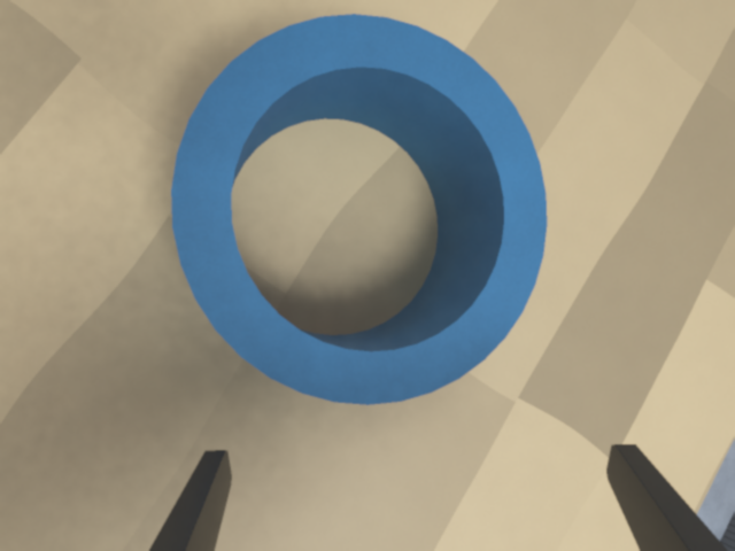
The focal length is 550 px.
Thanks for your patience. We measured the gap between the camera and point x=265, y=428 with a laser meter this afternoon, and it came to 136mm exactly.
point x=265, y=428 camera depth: 136mm
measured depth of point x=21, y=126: 122mm
